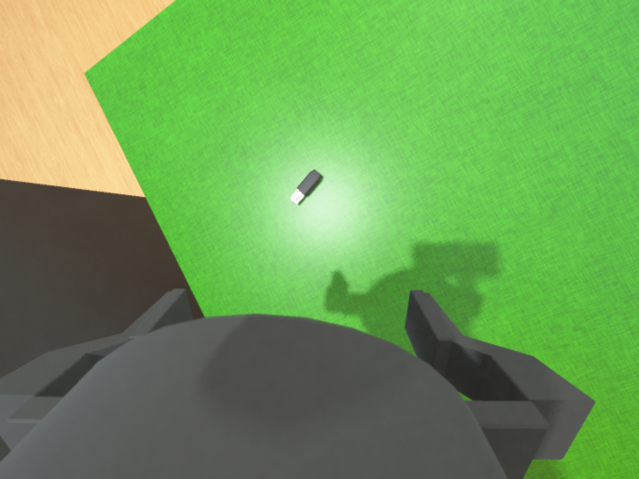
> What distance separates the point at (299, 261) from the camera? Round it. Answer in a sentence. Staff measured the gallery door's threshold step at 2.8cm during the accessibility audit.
The z-distance from the camera to the point at (299, 261) is 33cm.
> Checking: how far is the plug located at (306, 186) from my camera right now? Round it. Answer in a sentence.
The depth of the plug located at (306, 186) is 31cm.
